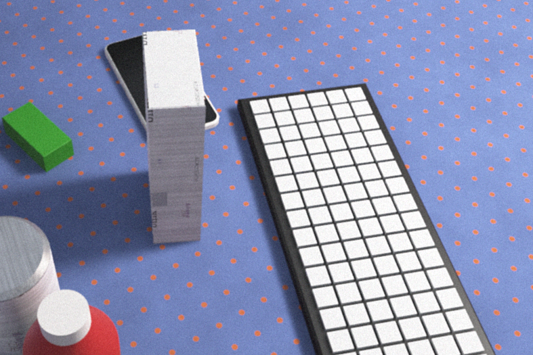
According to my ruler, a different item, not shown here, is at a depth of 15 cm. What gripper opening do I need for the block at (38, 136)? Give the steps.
Depth ≈ 69.8 cm
Endpoints: (23, 150), (51, 122)
Apparent size = sqrt((51 - 23)^2 + (150 - 122)^2) = 40 px
Focal length ≈ 770 px
Real size = depth * apparent size / focal length = 69.8 * 40 / 770 = 3.6 cm
